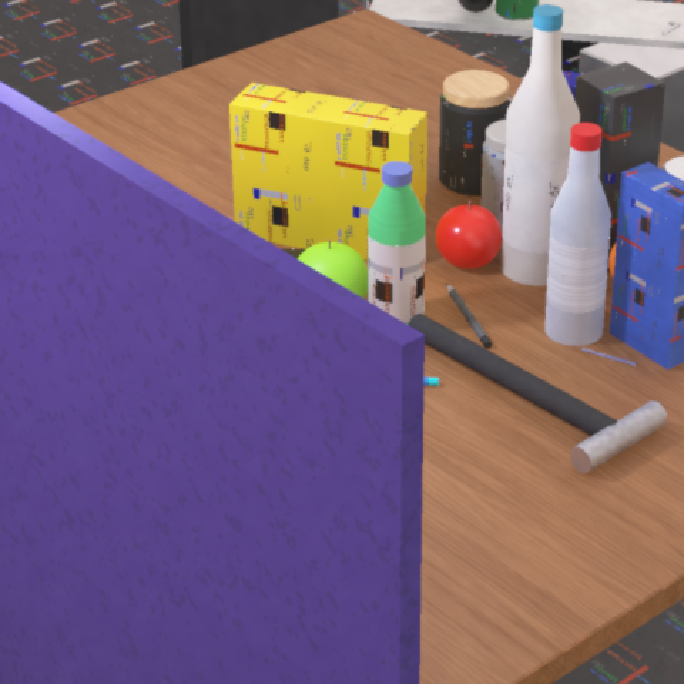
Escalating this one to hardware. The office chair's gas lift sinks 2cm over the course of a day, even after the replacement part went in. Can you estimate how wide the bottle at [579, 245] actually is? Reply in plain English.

It's about 6cm across.

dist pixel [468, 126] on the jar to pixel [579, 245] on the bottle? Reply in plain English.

34cm or so.

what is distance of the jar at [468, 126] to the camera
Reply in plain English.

It's roughly 222cm from the lens.

